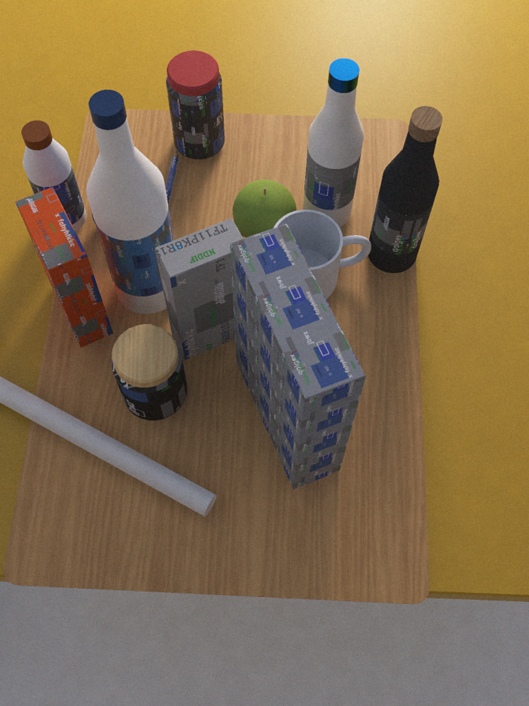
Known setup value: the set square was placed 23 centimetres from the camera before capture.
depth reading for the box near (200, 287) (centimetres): 81.6
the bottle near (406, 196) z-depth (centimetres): 85.9
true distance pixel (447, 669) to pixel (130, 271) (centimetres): 118.7
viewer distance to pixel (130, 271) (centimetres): 87.8
